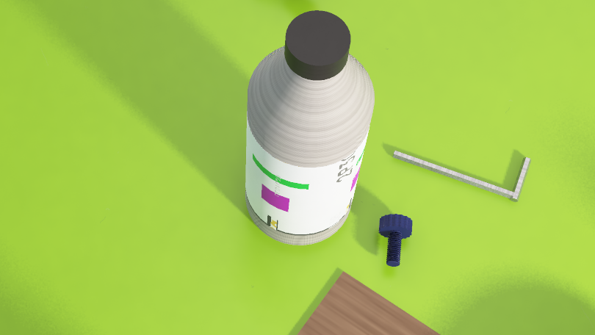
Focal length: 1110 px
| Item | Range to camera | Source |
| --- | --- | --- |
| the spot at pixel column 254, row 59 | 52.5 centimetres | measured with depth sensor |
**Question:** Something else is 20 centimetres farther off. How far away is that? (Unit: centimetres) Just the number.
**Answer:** 72.5

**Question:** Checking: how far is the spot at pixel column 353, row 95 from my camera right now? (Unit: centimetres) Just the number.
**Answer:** 40

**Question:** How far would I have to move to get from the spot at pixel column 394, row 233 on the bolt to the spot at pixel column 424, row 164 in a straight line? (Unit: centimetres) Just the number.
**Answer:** 4

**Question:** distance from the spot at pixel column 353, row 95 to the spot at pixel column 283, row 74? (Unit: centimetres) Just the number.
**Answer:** 2.7

